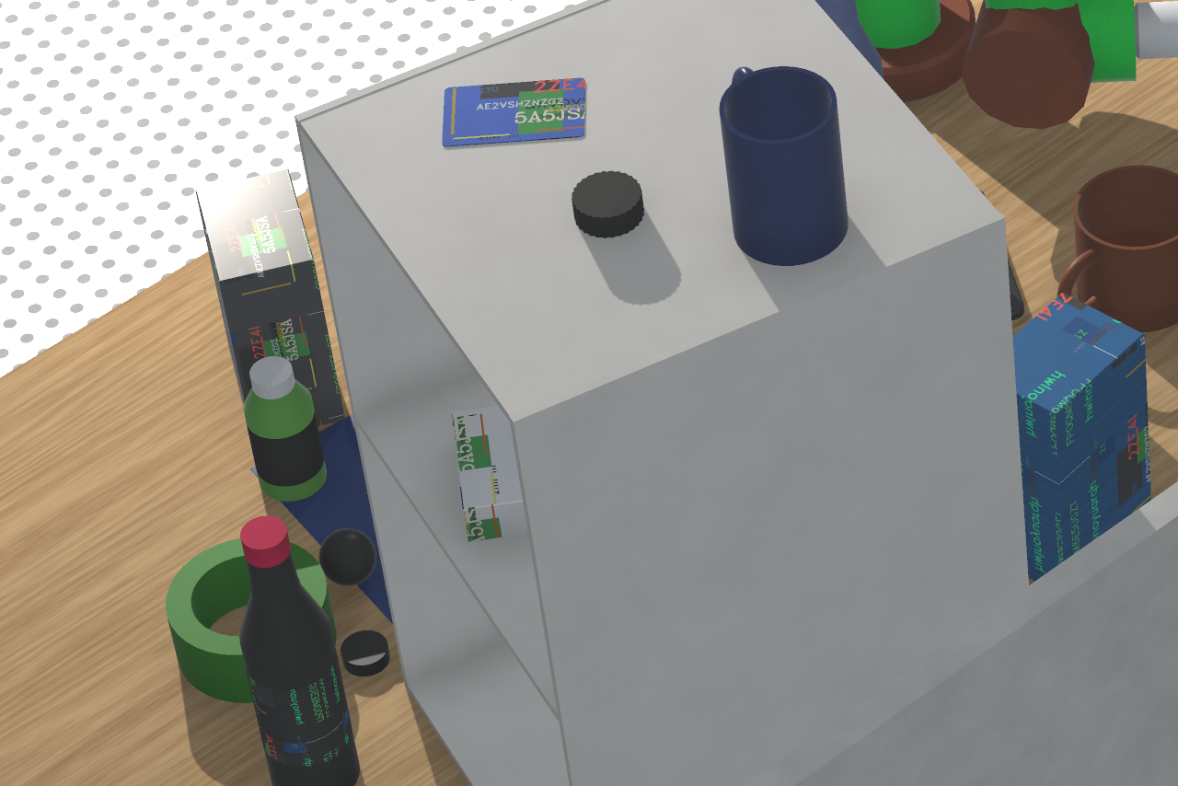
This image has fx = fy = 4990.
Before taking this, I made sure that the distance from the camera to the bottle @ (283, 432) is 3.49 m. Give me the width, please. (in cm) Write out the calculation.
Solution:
Distance from the camera ≈ 349.0 cm, as given
Edges: (248, 435), (316, 421)
Size in the image = √((316 - 248)² + (435 - 421)²) = 69 px
Physical size = distance from the camera · size in the image / focal length = 349.0 · 69 / 4990 = 4.8 cm
